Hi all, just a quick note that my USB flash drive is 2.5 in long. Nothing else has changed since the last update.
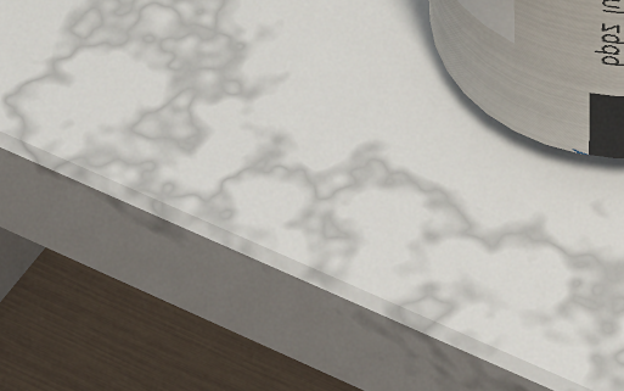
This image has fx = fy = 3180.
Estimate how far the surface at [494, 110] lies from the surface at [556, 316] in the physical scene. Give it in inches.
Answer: 1.7 in
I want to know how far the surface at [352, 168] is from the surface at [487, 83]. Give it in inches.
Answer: 1.2 in
